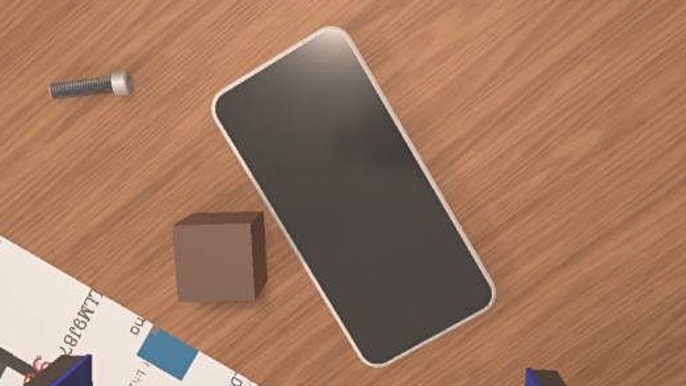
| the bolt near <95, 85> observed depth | 0.38 metres. |
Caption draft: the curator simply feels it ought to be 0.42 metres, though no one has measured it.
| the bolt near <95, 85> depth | 0.38 metres. |
